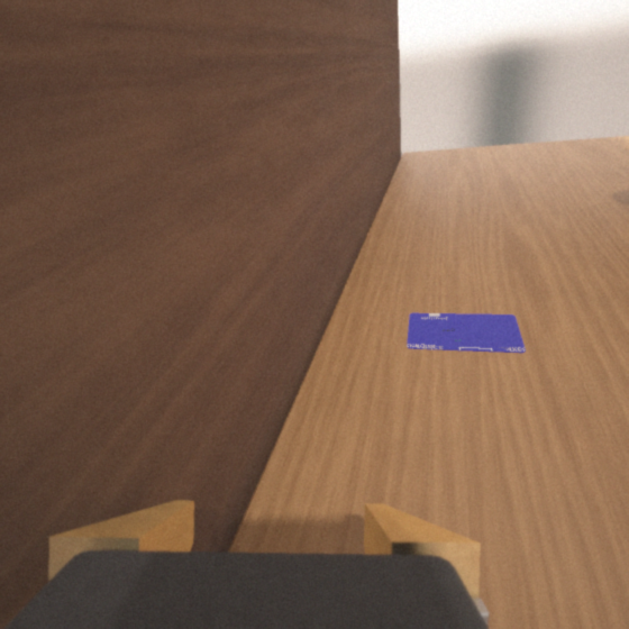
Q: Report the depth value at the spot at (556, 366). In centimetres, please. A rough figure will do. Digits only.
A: 30
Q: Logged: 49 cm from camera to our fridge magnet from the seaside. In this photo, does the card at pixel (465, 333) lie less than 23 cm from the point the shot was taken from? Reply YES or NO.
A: NO.
